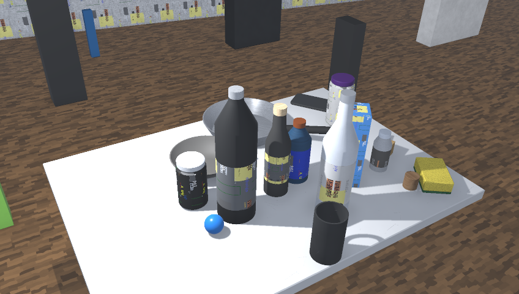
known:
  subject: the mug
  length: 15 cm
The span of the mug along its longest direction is 15 cm.
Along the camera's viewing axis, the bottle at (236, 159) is 108 cm out.
